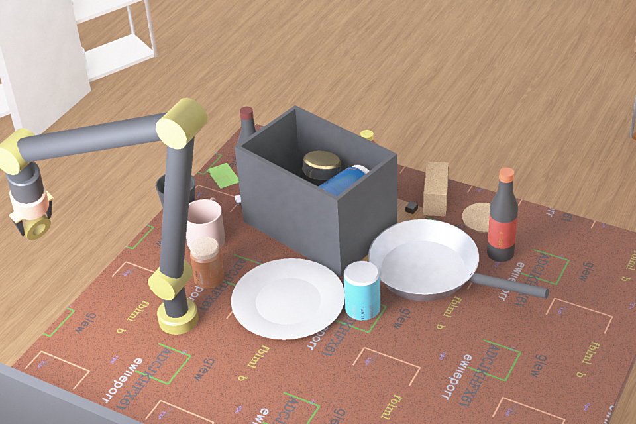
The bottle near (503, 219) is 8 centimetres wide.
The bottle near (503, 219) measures 8 centimetres across.
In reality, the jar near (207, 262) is 9 centimetres wide.
